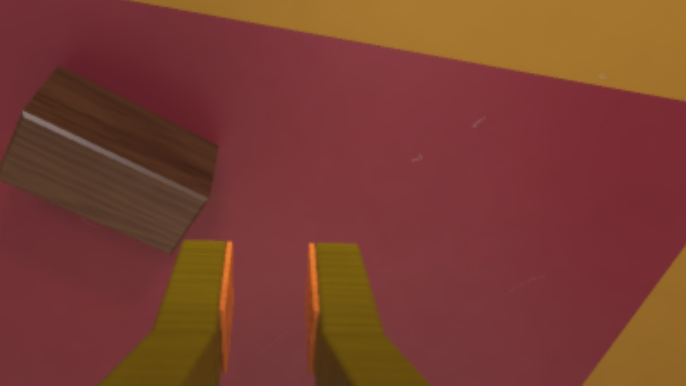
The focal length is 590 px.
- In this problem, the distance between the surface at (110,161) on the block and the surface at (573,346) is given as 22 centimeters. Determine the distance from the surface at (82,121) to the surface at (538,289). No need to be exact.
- 19 centimeters.
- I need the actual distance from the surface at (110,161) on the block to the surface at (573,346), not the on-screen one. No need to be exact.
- 22 centimeters.
